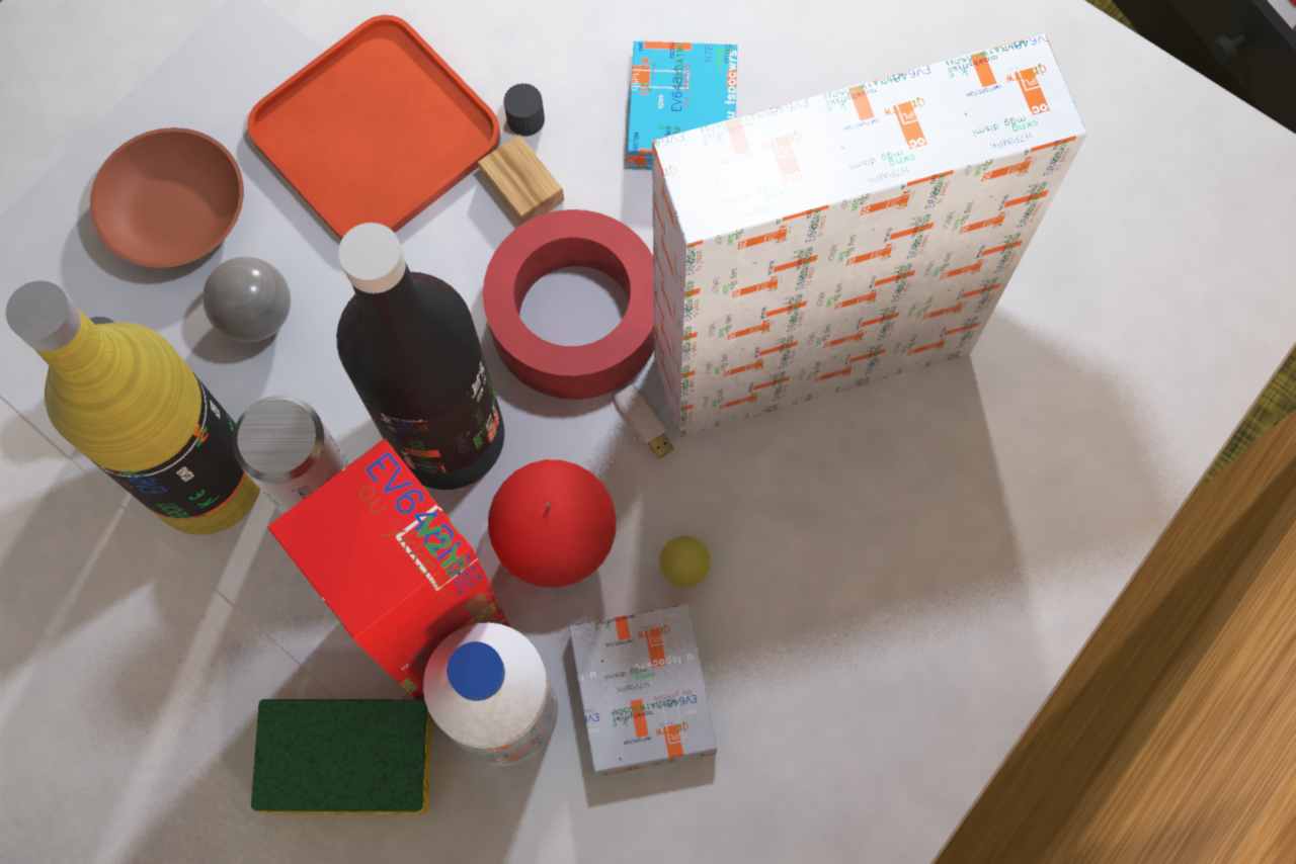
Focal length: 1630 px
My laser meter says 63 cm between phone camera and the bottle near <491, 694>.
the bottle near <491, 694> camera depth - 63 cm
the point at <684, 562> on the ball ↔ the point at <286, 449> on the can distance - 18.5 cm
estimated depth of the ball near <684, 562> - 73.7 cm
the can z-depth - 67.7 cm
